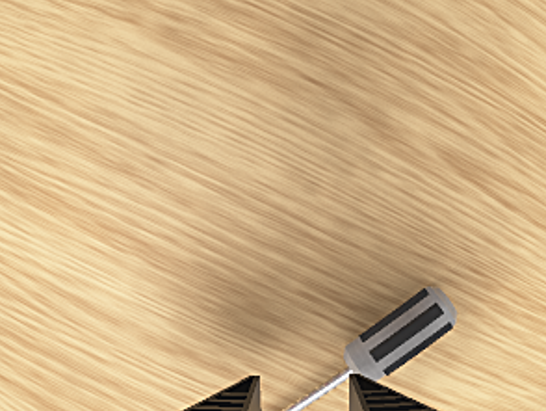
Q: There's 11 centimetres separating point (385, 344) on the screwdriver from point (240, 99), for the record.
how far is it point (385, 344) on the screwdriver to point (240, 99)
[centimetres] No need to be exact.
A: 11 centimetres.
